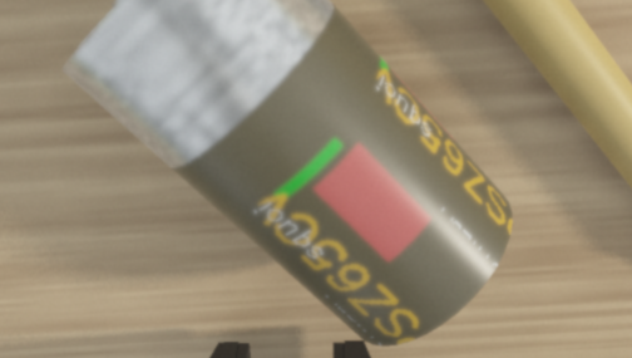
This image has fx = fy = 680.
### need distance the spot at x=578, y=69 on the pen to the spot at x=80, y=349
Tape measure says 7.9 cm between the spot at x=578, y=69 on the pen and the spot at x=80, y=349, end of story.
7.9 cm

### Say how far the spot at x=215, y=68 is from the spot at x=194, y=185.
1.4 cm

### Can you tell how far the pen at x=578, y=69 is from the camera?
7.4 cm

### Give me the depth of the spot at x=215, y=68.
5.8 cm

